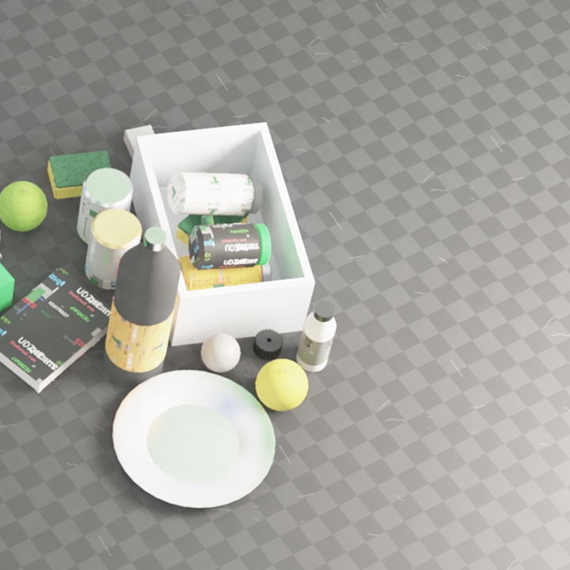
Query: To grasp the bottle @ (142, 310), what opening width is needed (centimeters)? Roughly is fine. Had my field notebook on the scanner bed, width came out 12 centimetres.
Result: 9 centimetres
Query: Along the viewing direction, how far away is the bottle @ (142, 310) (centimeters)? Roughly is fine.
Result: 440 centimetres
